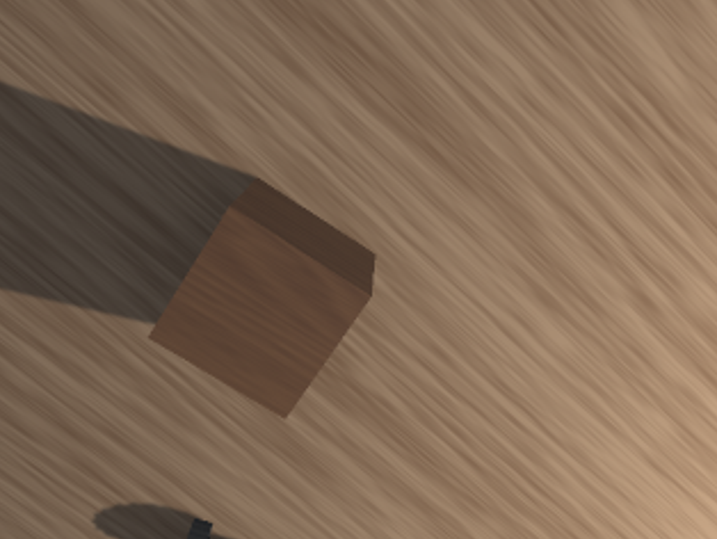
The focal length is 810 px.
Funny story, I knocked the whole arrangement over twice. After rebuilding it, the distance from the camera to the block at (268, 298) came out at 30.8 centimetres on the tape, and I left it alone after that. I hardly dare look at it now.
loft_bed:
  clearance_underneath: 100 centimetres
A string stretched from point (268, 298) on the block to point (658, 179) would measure 17.8 centimetres.
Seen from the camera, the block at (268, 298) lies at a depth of 30.8 centimetres.
